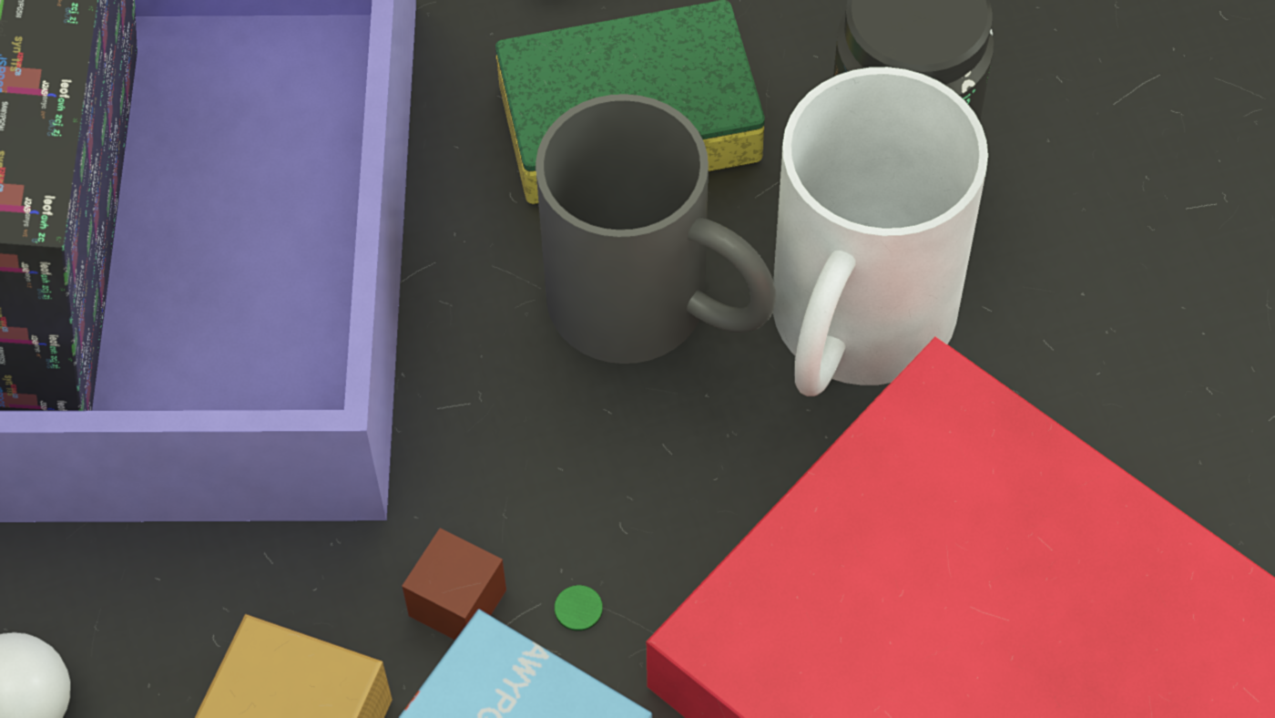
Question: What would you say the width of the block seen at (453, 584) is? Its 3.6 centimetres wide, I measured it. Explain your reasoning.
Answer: Real size = 3.6 cm (given)
There's nothing to calculate: the width is 3.6 cm.
